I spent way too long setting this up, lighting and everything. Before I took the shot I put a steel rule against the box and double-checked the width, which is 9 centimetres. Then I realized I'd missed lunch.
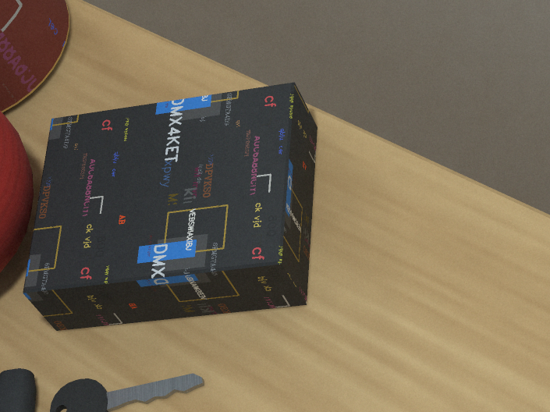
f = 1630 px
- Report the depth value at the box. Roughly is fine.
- The camera is separated from the box by 51 centimetres.
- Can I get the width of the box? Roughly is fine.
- In reality, the box is 9 centimetres wide.
